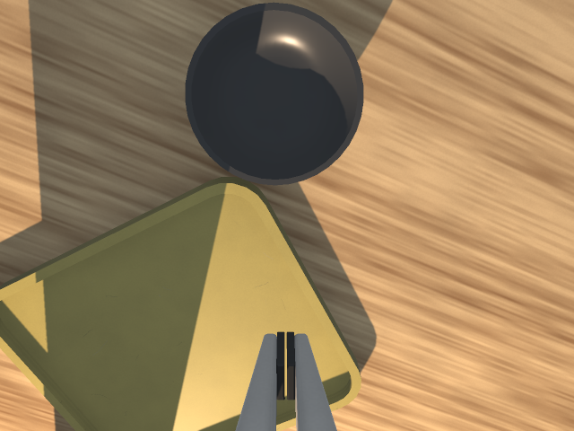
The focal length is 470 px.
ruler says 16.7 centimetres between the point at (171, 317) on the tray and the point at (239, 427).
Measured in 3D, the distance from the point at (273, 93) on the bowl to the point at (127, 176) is 7.9 centimetres.
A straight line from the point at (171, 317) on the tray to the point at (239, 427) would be 16.7 centimetres long.
